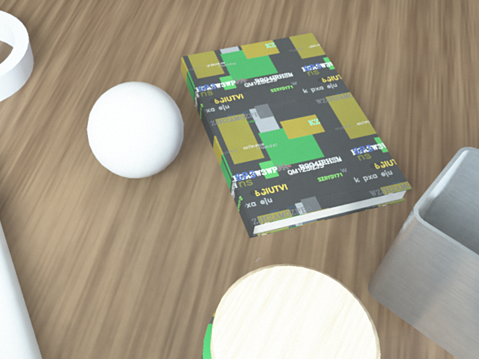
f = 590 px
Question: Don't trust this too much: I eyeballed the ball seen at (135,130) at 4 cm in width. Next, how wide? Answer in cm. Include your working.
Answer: Depth ≈ 39.4 cm
Edges: (87, 129), (183, 129)
Size in the image = 183 - 87 = 96 px
True size = depth · size in the image / focal length = 39.4 · 96 / 590 = 6.4 cm
